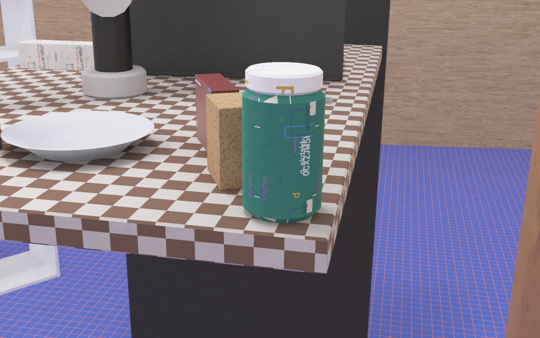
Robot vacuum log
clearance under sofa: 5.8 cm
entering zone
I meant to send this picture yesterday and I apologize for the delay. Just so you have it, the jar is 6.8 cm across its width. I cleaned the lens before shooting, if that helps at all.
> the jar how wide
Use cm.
6.8
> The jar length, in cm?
13.6
